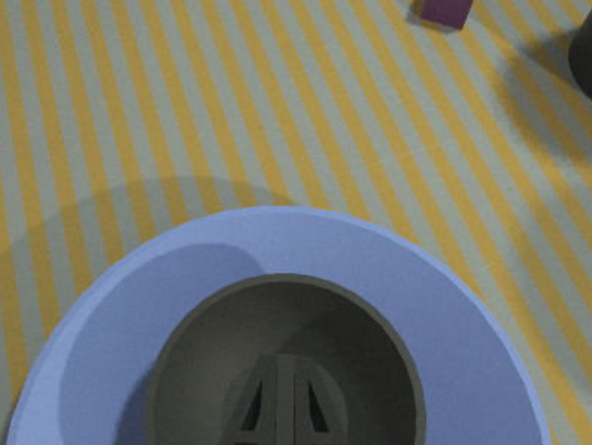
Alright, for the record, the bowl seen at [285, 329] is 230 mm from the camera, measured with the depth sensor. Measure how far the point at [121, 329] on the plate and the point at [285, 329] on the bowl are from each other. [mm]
63
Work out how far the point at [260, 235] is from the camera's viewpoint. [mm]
243
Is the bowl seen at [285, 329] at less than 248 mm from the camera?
Yes
